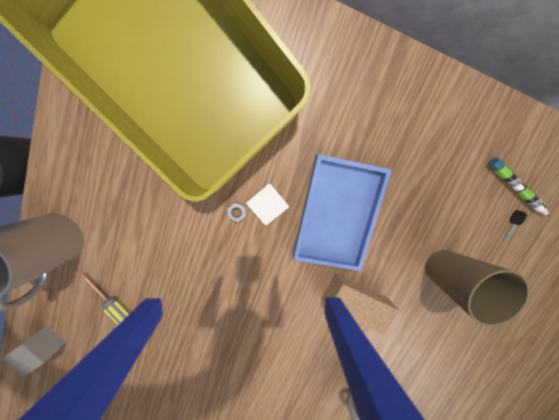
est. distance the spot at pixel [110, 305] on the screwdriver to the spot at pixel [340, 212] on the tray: 39 centimeters
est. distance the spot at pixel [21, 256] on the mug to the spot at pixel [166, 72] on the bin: 28 centimeters
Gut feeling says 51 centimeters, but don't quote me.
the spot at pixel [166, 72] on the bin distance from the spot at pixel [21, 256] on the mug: 28 centimeters
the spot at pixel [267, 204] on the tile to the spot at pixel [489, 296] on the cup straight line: 35 centimeters
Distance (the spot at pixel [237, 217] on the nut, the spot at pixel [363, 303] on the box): 24 centimeters
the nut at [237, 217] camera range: 34 centimeters
